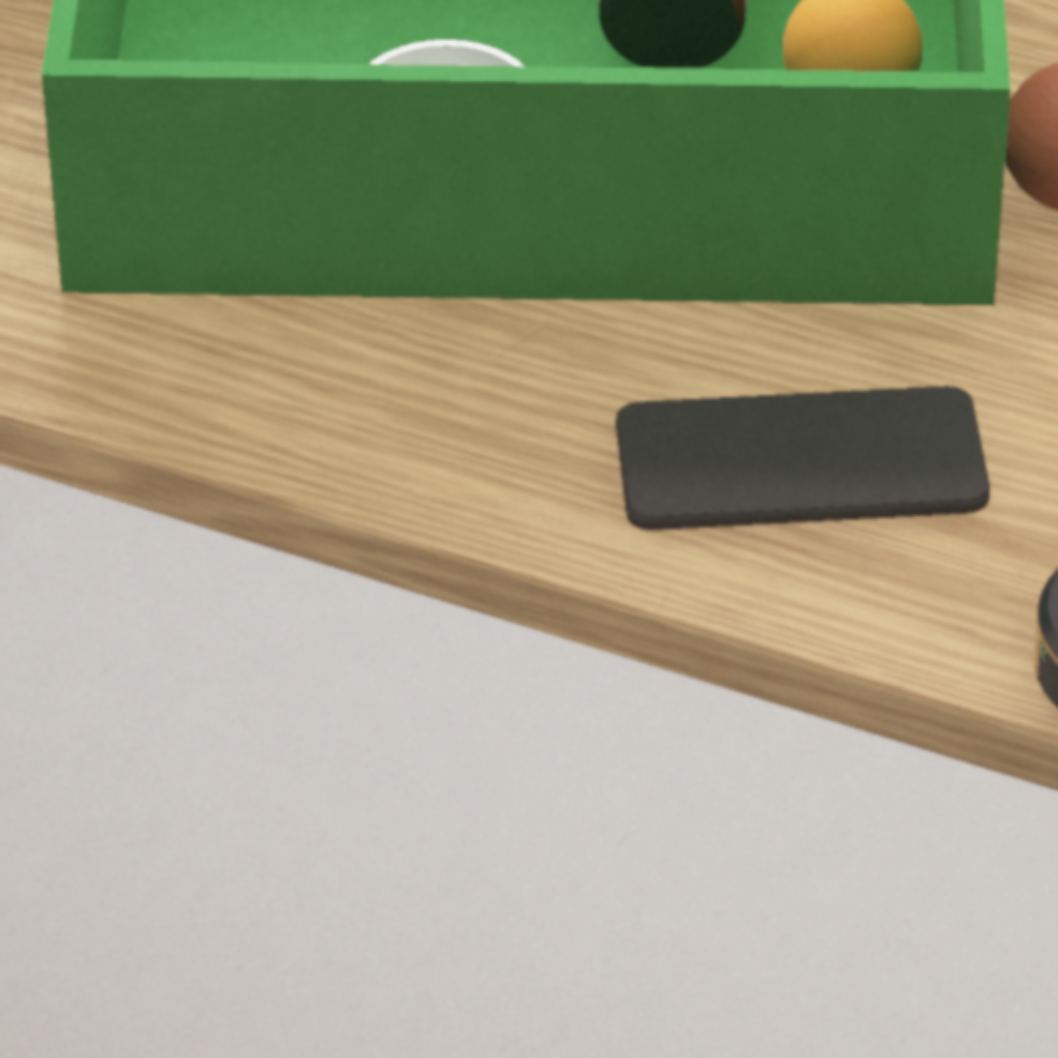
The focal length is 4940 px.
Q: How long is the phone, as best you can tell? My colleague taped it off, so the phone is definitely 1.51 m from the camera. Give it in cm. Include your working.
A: Depth = 151.0 cm (from the question)
Edge pixels: (621, 467), (981, 448)
Apparent size = √((981 − 621)² + (467 − 448)²) = 361 px
Physical size = depth × apparent size / focal length = 151.0 × 361 / 4940 = 11.0 cm
